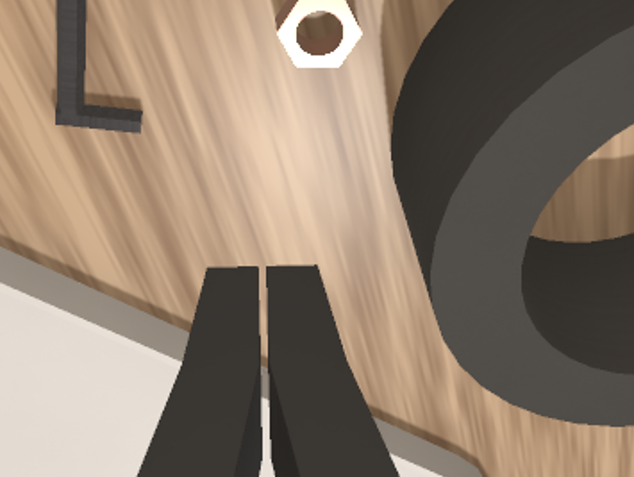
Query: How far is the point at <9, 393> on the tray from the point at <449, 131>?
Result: About 0.161 meters
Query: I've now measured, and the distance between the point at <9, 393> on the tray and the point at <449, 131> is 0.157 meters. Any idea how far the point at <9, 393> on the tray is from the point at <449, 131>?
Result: 0.157 meters
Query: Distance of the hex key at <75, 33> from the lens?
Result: About 0.162 meters
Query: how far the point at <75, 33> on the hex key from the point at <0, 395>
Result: About 0.123 meters
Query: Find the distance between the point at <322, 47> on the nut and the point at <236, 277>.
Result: About 0.09 meters
